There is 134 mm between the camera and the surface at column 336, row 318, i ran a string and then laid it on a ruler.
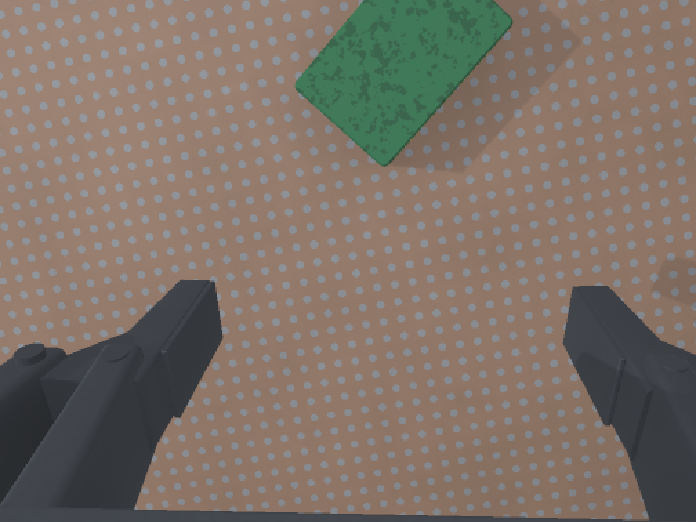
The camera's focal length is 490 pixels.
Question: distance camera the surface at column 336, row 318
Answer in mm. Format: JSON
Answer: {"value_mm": 134}

